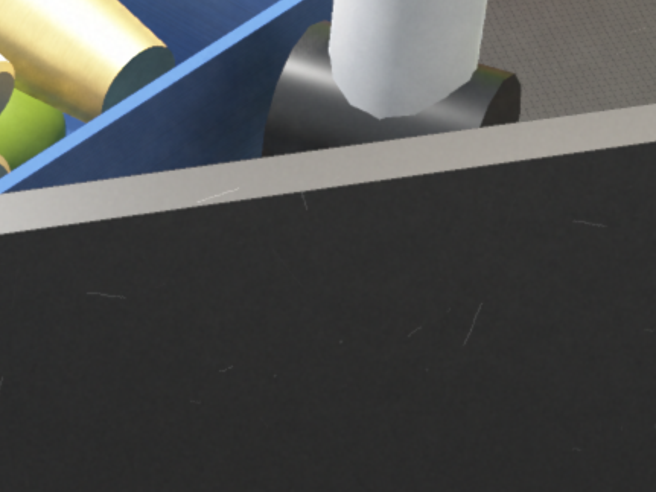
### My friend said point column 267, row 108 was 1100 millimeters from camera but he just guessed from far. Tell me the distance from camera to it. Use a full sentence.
Relative to the camera, point column 267, row 108 sits at a depth of 1221 millimeters.

